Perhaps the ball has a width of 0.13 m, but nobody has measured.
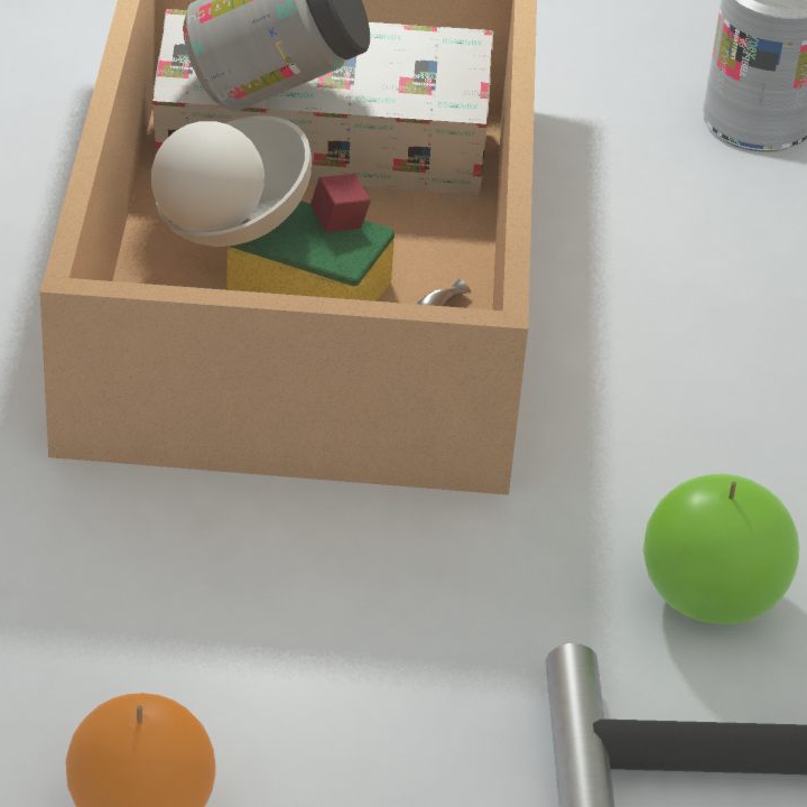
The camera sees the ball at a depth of 1.42 m.
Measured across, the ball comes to 0.07 m.
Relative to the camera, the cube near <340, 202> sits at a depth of 1.46 m.
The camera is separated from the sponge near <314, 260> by 1.46 m.
